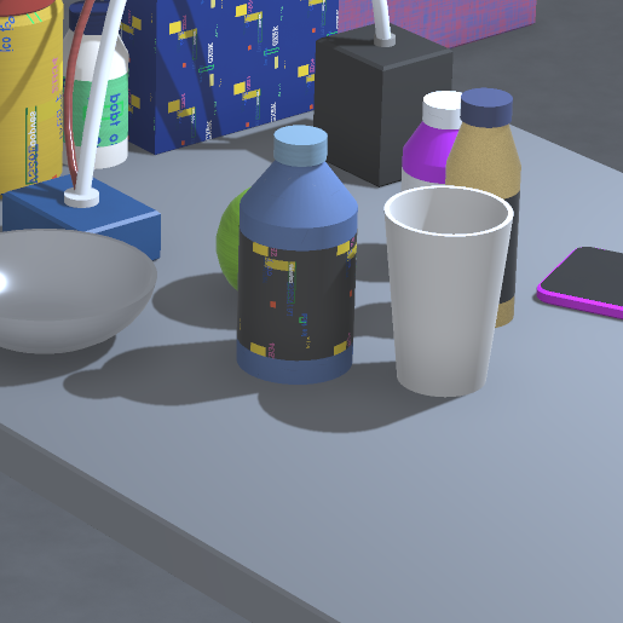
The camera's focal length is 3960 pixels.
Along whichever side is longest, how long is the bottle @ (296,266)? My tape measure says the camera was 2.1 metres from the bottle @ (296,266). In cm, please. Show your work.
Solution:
Distance from the camera ≈ 210.0 cm (from the question)
Edges: (293, 384), (301, 126)
Apparent size = √((301 − 293)² + (384 − 126)²) = 258 px
Real size = distance from the camera × apparent size ÷ focal length = 210.0 × 258 ÷ 3960 = 13.7 cm
